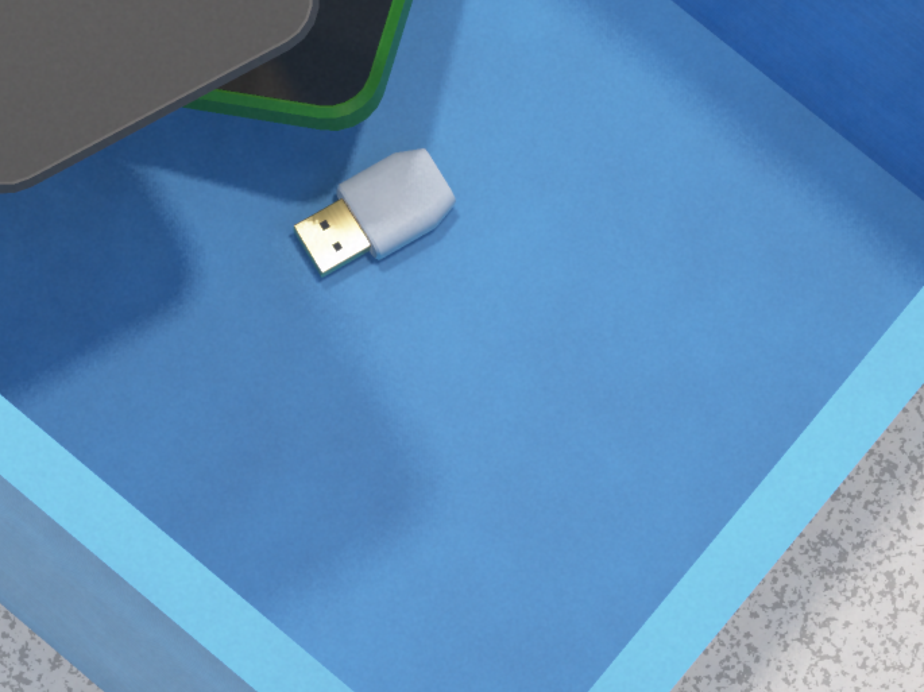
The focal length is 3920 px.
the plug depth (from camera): 81.8 cm
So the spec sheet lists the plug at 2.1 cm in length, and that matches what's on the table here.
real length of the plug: 2.1 cm
